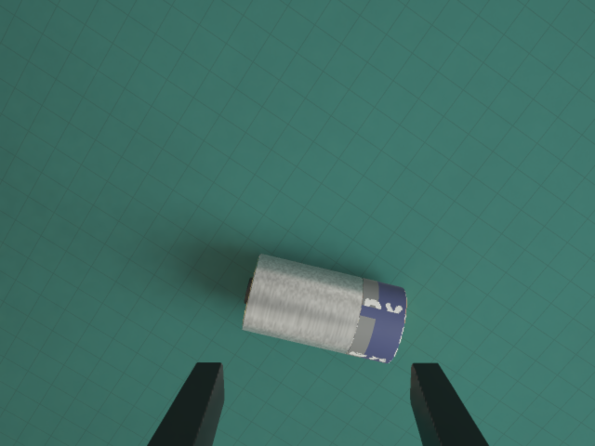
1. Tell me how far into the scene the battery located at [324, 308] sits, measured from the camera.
17.4 centimeters
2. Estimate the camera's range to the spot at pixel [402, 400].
21 centimeters
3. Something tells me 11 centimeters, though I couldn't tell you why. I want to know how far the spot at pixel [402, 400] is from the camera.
21 centimeters
